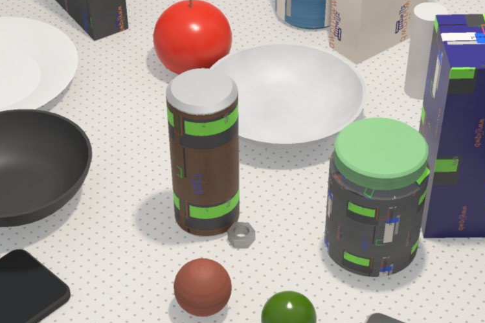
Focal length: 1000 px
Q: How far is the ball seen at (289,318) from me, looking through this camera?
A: 68.9 cm
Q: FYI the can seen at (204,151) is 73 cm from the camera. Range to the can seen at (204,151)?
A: 73 cm
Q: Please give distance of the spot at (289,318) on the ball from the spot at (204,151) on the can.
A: 13.7 cm
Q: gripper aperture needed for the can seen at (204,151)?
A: 5.1 cm
